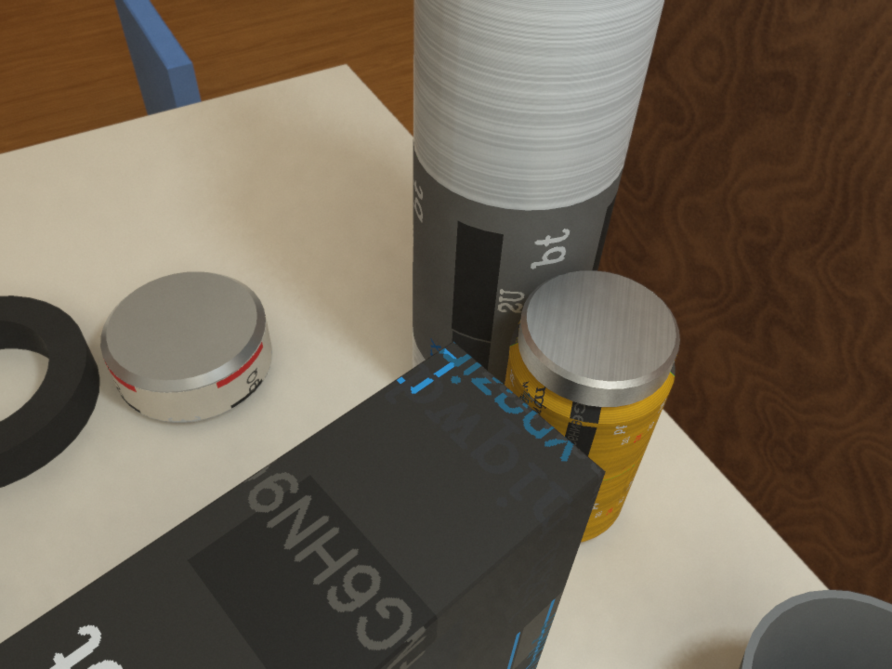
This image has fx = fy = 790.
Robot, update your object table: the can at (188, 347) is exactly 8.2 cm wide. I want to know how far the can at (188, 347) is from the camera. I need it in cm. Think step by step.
Actual size = 8.2 cm (your figure)
Endpoints: (106, 364), (268, 330)
Size in pixels = √((268 − 106)² + (364 − 330)²) = 166 px
Depth = focal length × actual size ÷ size in pixels = 790 × 8.2 ÷ 166 = 39.0 cm
